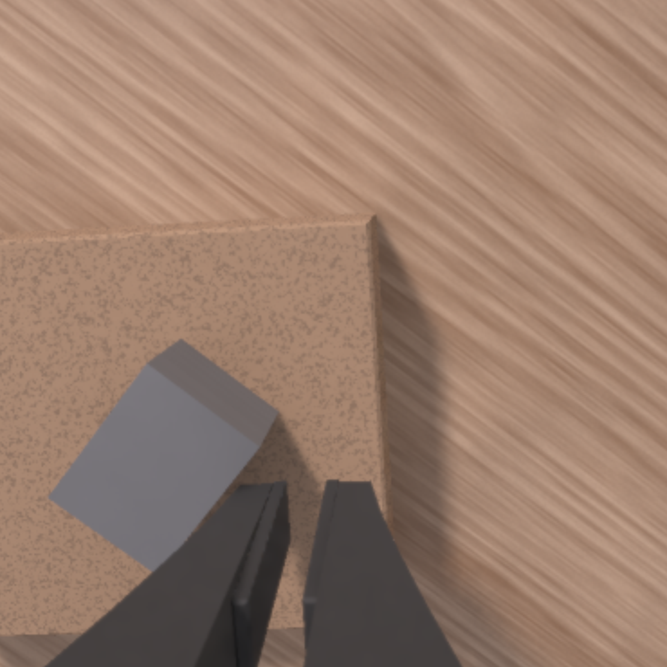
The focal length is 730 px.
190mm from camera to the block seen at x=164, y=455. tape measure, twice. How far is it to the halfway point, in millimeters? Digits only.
95
